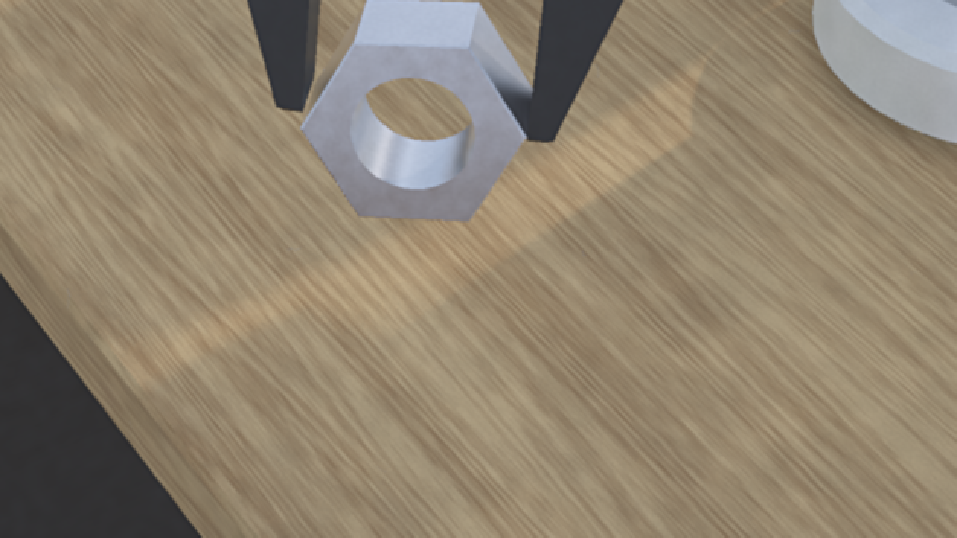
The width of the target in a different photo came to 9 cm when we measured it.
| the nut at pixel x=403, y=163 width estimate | 4 cm |
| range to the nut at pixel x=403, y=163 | 44 cm |
